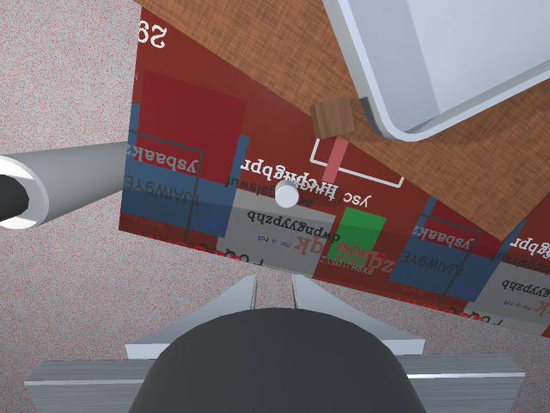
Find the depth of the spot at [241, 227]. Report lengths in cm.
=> 32.5
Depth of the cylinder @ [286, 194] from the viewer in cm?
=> 27.8
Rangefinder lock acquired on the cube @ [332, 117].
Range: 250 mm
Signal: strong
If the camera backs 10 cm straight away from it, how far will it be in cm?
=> 35
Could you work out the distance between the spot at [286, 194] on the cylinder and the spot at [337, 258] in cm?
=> 12.8
